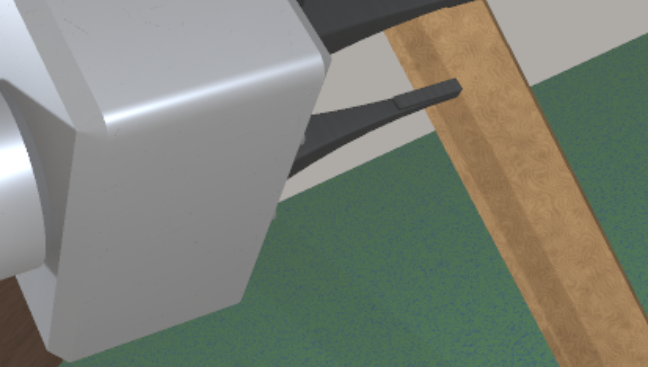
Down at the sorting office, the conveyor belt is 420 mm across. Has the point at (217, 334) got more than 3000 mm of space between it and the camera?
Yep

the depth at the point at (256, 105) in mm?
270

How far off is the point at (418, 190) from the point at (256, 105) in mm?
3771

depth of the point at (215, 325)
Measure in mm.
3801

